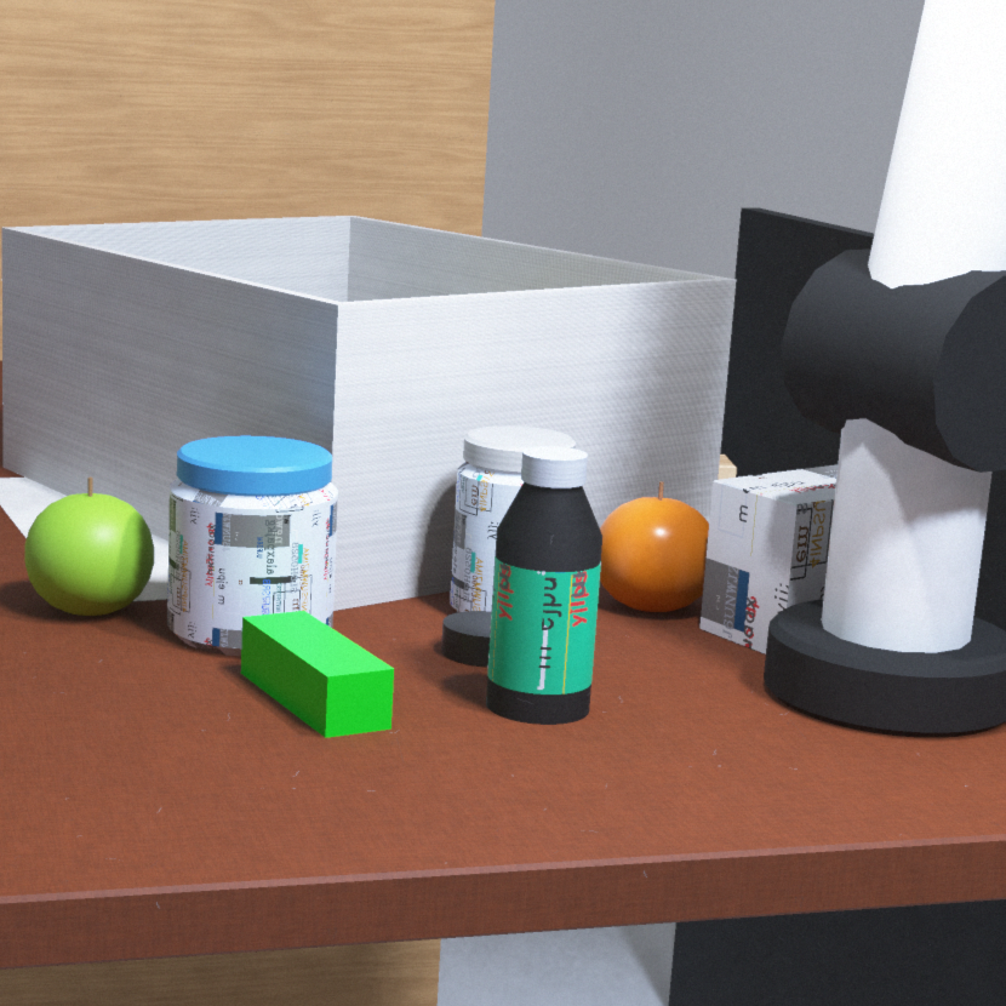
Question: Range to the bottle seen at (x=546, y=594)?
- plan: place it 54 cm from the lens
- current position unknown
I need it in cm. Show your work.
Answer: Actual span ≈ 4.8 cm
Opposite edges: (494, 581), (598, 589)
Apparent span = √((598 - 494)² + (589 - 581)²) = 104 px
Focal length ≈ 1970 px
Distance from the camera = focal length · actual span / apparent span = 1970 · 4.8 / 104 = 90.9 cm
